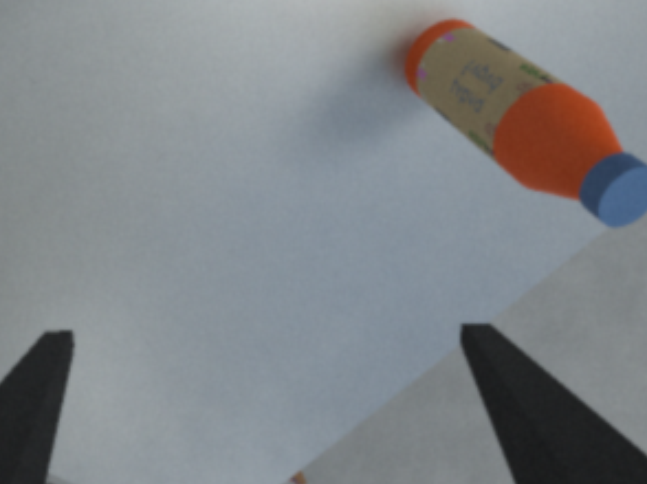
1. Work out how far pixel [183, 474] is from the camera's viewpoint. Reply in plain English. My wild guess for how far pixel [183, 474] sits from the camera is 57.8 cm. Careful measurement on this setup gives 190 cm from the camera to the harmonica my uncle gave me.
I'd say 58.5 cm.
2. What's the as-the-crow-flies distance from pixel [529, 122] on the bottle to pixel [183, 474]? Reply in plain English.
roughly 38.3 cm
